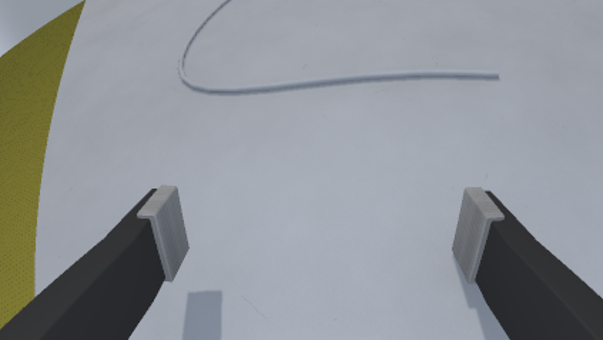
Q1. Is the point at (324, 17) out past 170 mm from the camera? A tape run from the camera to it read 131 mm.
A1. No

